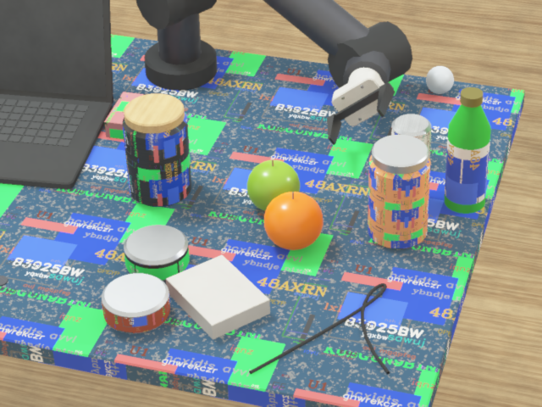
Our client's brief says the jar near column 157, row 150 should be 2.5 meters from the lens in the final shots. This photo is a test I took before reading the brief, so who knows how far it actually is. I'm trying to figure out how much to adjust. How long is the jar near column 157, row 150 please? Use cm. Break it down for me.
Distance from the camera ≈ 202.8 cm
Edges: (152, 94), (163, 206)
Apparent size = √((163 - 152)² + (206 - 94)²) = 113 px
Focal length ≈ 1460 px
True size = distance from the camera × apparent size / focal length = 202.8 × 113 / 1460 = 15.7 cm
